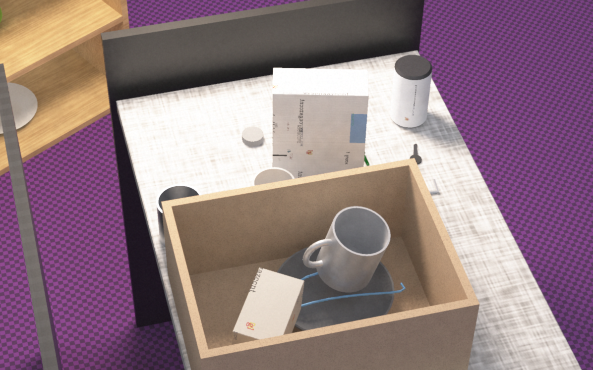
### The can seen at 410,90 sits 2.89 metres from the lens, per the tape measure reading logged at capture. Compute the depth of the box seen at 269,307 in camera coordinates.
2.41 metres

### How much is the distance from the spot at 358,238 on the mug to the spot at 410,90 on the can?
0.45 metres

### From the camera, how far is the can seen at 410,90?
2.89 metres

